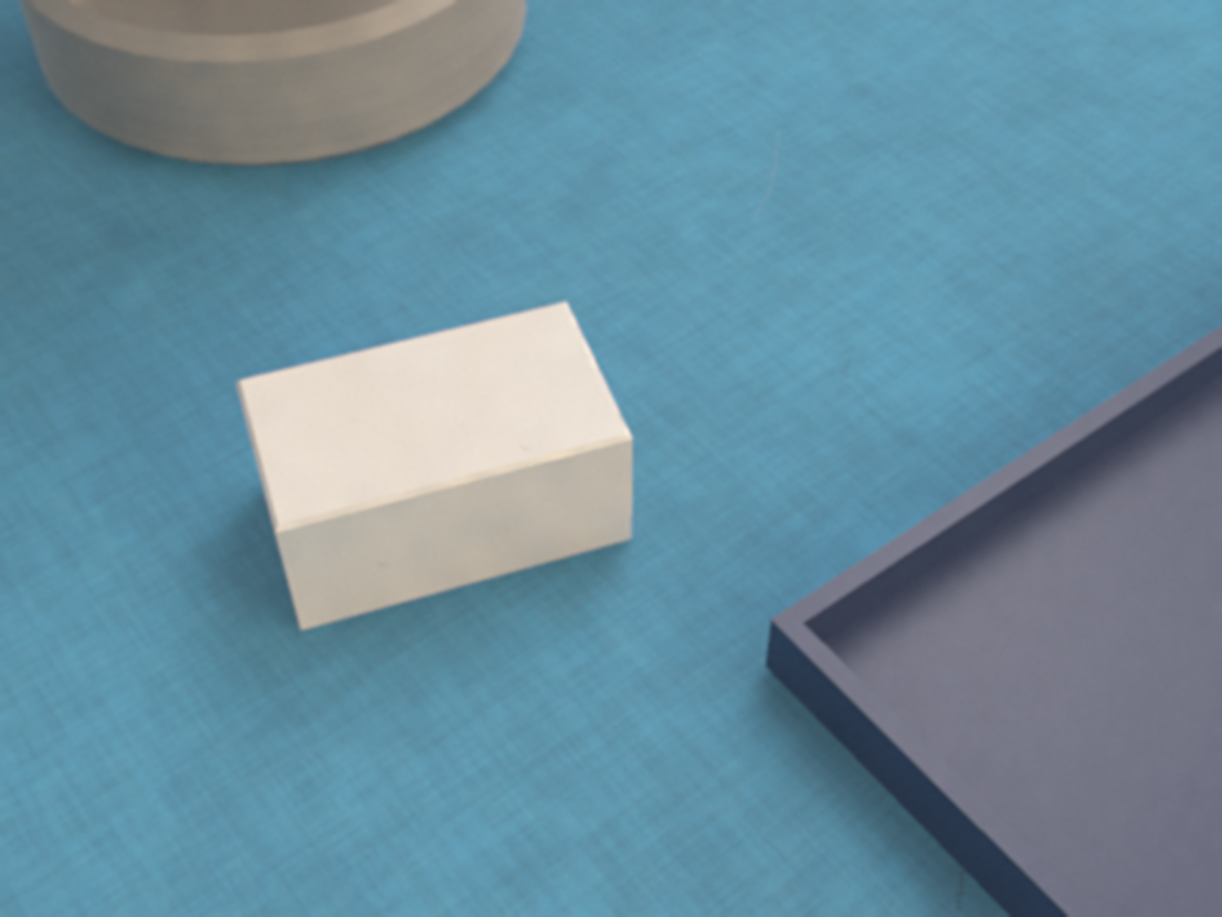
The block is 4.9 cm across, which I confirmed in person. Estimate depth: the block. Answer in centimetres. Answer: 20.8 centimeters
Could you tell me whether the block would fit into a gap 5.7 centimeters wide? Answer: yes
